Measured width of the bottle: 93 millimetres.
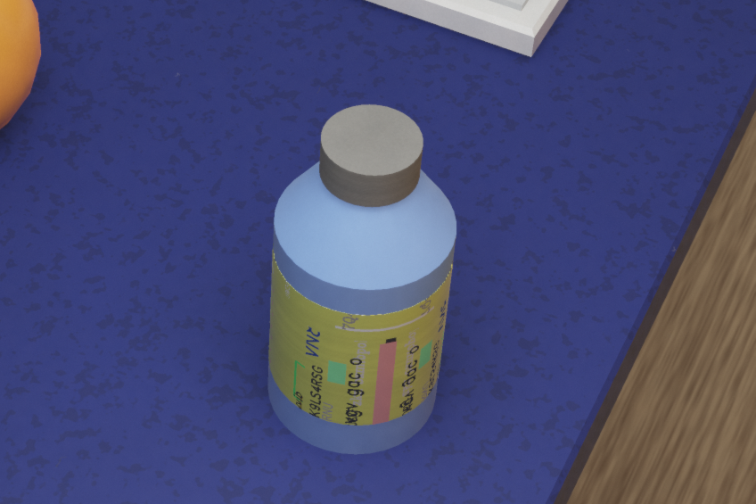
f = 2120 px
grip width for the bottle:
93 millimetres
